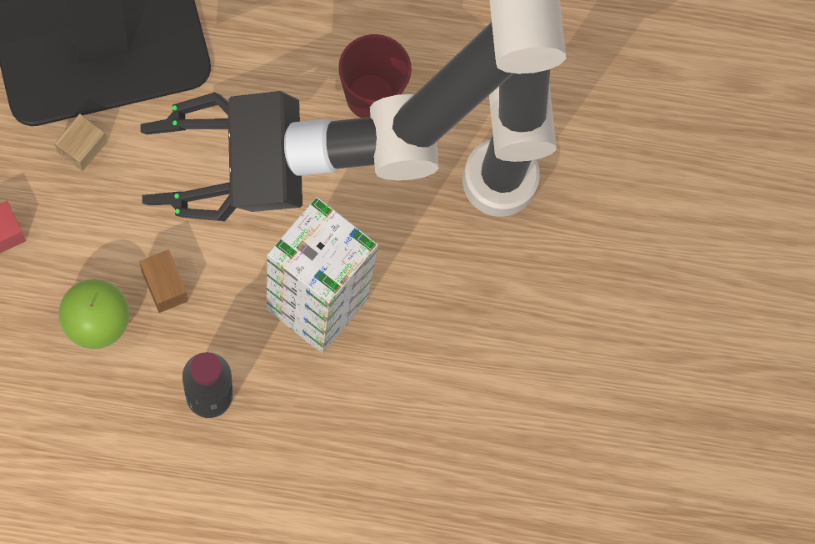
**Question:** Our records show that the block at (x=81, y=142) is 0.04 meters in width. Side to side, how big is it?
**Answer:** 0.04 meters

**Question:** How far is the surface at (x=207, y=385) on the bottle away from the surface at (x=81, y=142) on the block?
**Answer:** 0.31 meters

